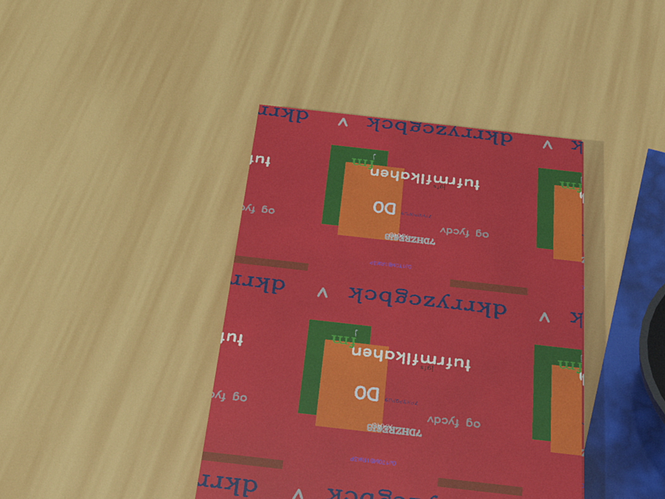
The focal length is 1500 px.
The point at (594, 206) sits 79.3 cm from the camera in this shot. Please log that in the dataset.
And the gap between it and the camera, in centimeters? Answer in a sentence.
That's 79.3 cm.
